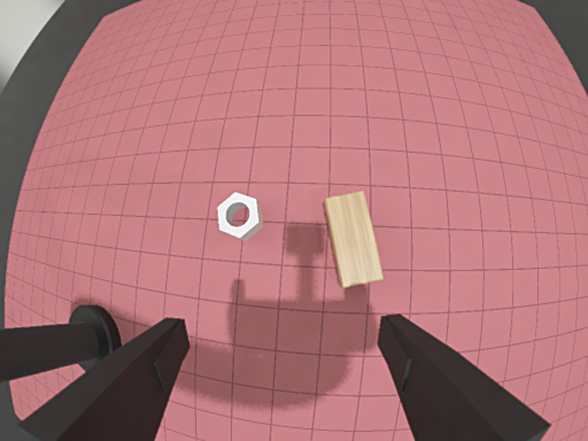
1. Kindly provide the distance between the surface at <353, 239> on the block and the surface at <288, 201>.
about 0.082 m
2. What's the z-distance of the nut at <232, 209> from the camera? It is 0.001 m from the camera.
It looks closer to 0.264 m, so I'd double-check that 0.001 m.
